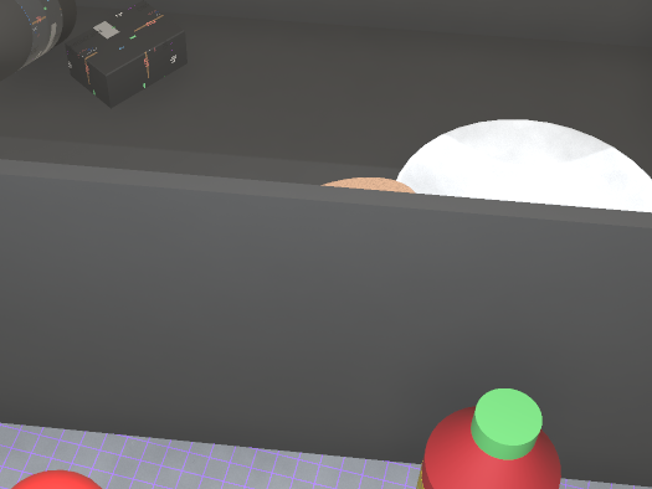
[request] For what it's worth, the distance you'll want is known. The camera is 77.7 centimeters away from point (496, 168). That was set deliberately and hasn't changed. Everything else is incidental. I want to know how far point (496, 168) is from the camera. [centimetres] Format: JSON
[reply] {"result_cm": 77.7}
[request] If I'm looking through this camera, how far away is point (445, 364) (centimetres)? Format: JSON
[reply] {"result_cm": 55.2}
